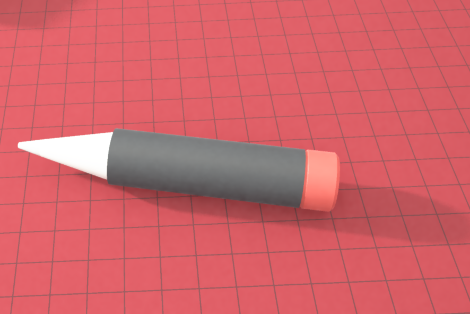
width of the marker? approximately 18 mm
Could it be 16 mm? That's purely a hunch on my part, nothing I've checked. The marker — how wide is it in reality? approximately 18 mm
